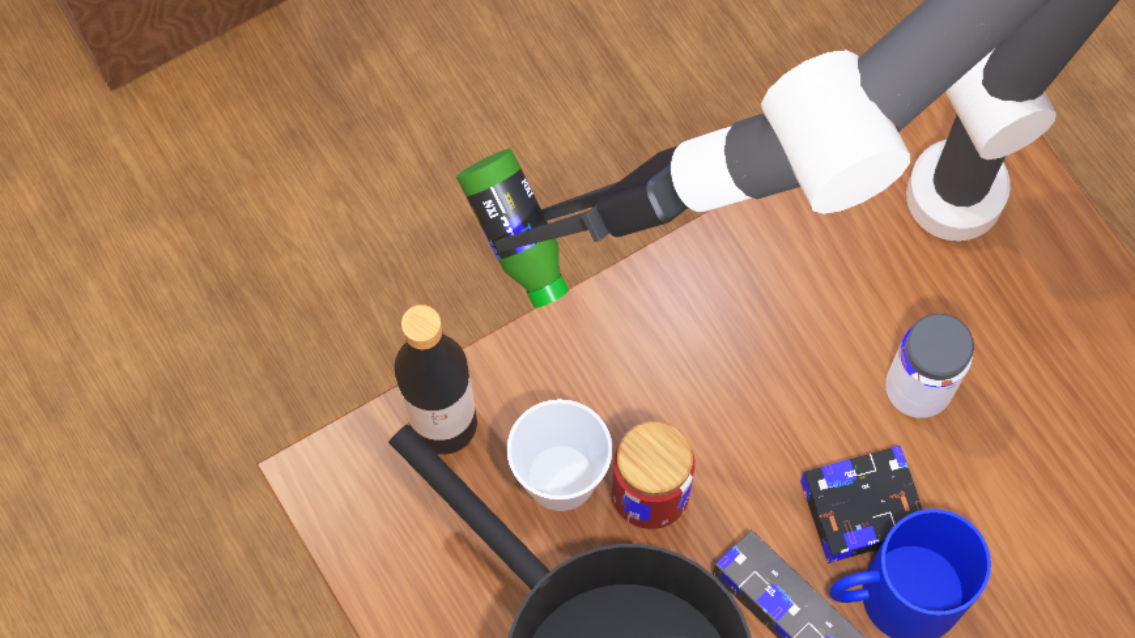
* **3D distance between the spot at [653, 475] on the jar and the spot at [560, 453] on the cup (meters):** 0.14
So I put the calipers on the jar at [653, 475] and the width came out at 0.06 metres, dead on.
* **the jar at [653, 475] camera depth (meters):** 1.39
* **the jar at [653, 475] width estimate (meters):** 0.06
